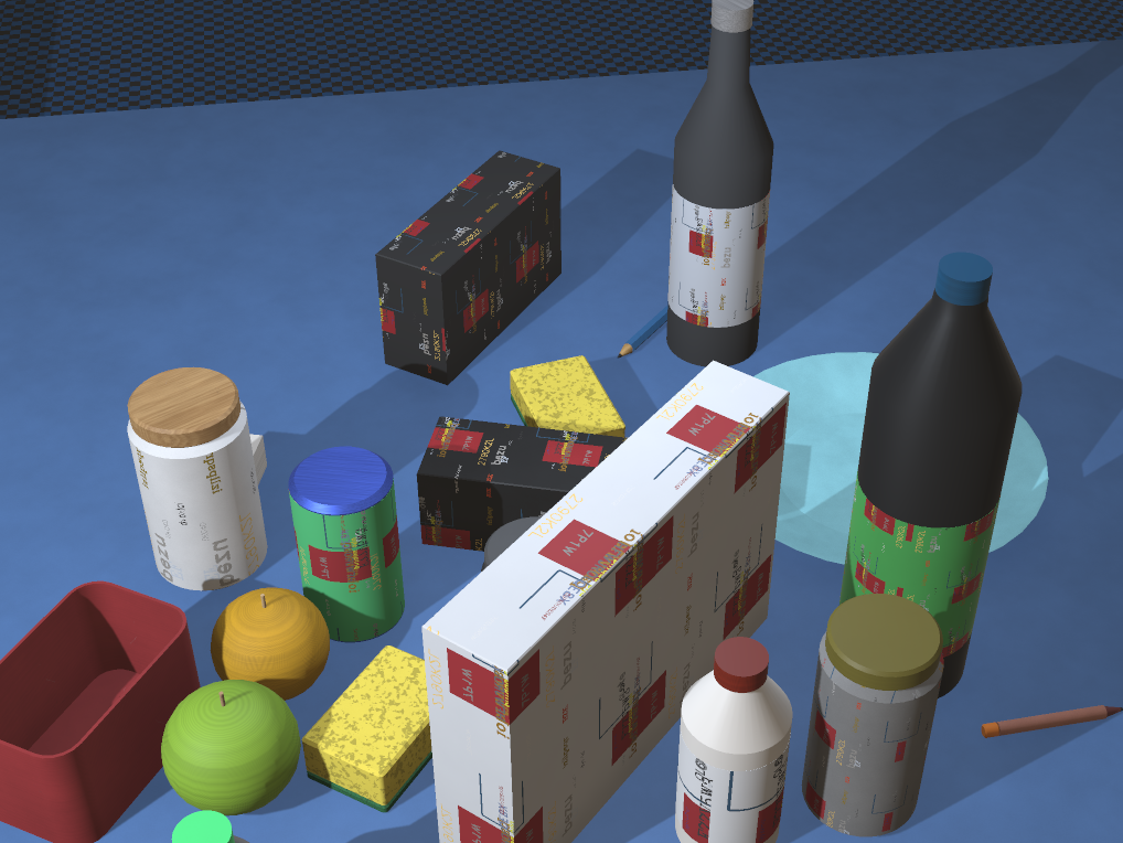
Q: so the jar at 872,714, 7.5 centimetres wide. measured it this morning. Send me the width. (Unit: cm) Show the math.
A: Actual size = 7.5 cm (given)
Answer: 7.5 cm
